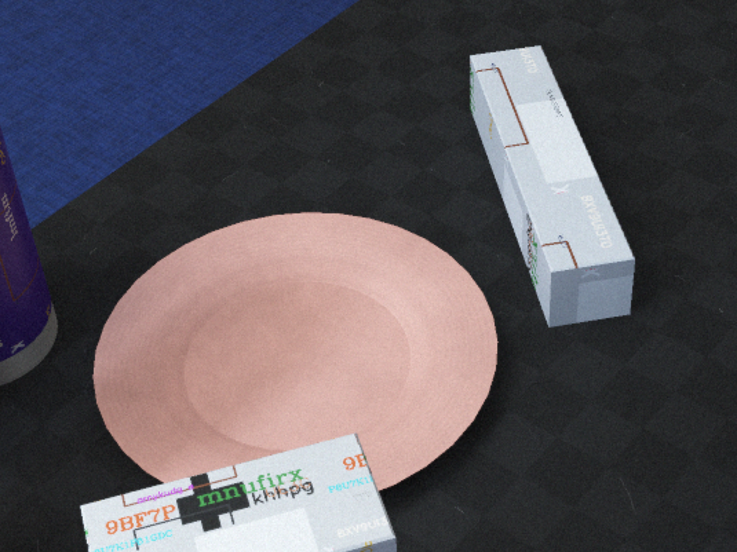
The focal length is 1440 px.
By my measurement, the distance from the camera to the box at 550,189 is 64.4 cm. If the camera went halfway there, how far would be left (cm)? 32.2
